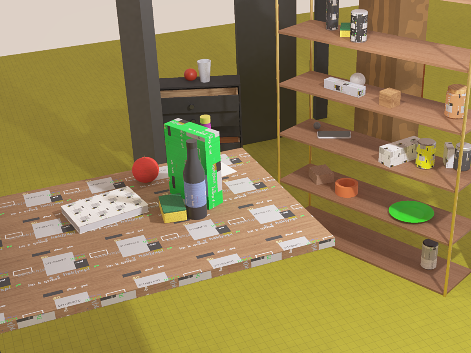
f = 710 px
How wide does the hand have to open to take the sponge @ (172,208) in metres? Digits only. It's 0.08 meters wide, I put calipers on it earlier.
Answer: 0.08
